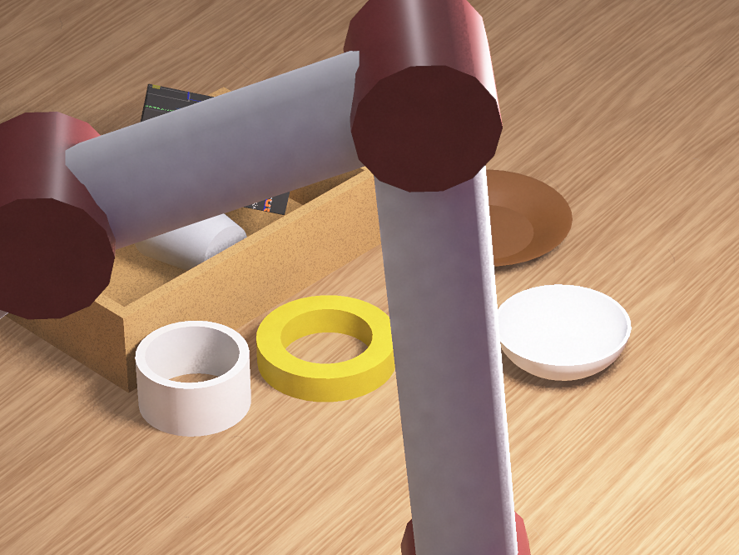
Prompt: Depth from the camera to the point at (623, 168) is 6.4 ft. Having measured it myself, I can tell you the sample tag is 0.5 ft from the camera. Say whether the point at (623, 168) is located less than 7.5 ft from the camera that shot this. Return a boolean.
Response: true

